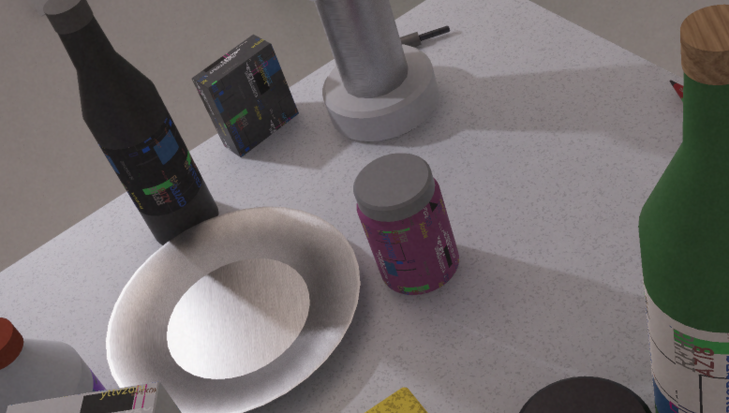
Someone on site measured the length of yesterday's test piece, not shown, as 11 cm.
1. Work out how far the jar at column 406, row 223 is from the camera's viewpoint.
Close to 67.5 cm.
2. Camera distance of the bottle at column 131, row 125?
Its depth is about 74.3 cm.
